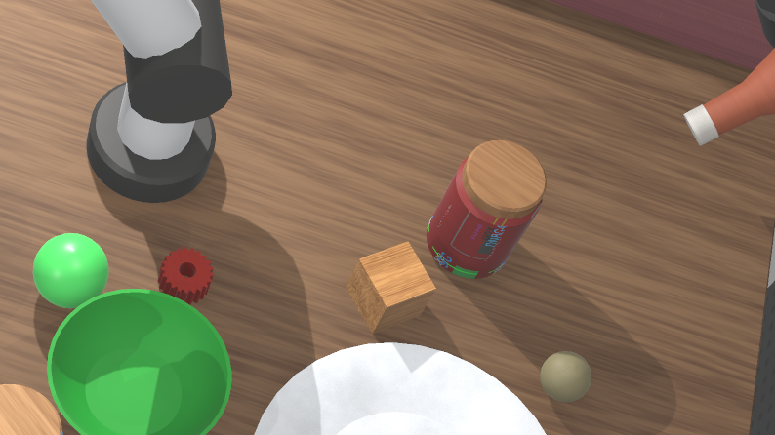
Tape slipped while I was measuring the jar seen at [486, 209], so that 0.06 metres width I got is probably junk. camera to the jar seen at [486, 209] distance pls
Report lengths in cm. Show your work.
Physical size ≈ 6.8 cm
Opposite edges: (448, 187), (524, 231)
Apparent size = √((524 - 448)² + (231 - 187)²) = 88 px
Focal length ≈ 1770 px
Depth = focal length × physical size / apparent size = 1770 × 6.8 / 88 = 136.8 cm
